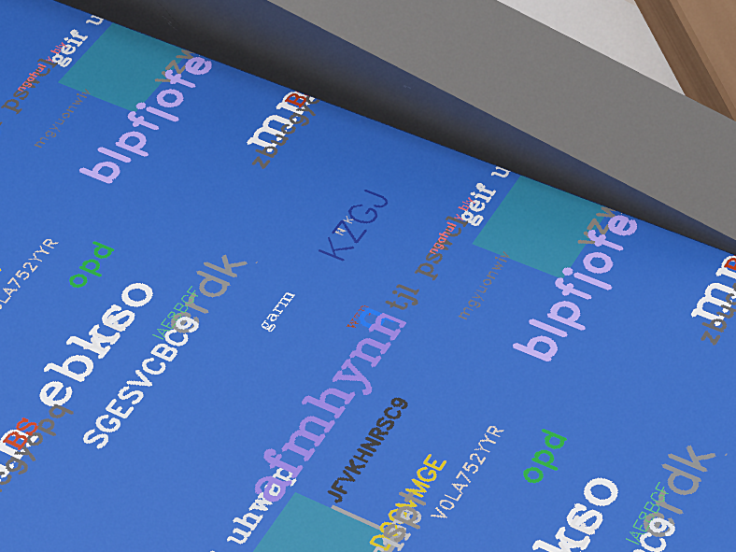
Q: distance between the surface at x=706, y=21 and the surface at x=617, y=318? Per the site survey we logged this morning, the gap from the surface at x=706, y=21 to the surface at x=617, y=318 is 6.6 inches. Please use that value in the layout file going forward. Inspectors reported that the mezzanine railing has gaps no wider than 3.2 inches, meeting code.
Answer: 6.6 inches
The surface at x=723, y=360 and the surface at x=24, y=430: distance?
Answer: 2.8 inches
